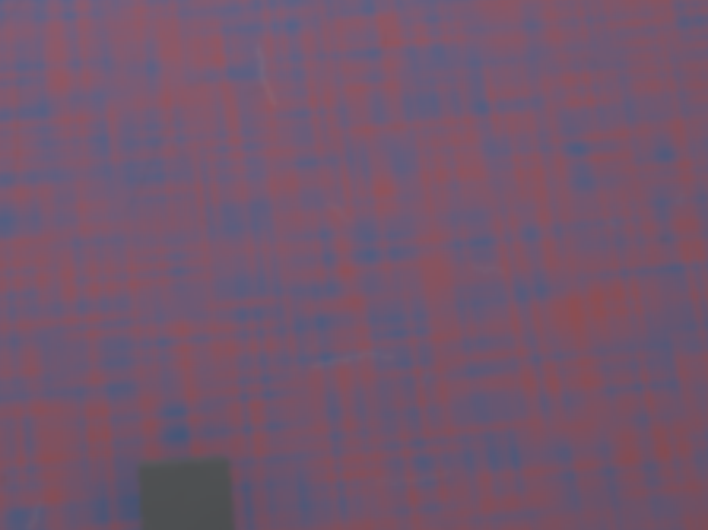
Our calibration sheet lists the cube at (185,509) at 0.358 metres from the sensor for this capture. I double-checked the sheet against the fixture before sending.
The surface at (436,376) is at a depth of 0.411 metres.
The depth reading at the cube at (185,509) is 0.358 metres.
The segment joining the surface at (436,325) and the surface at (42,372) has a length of 0.149 metres.
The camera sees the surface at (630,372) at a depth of 0.426 metres.
